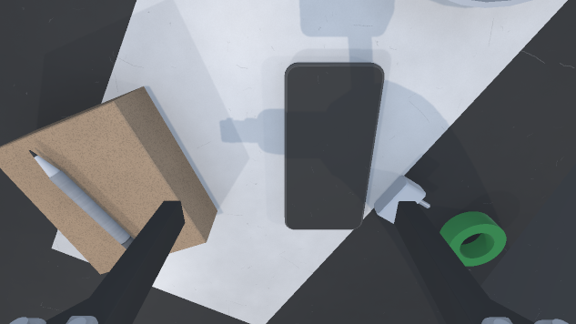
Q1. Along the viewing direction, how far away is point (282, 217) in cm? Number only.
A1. 27.9

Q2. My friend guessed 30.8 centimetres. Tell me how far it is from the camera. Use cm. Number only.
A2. 27.9

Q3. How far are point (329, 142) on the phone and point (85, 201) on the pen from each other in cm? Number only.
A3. 18.9

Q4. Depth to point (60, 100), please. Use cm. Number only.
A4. 22.6

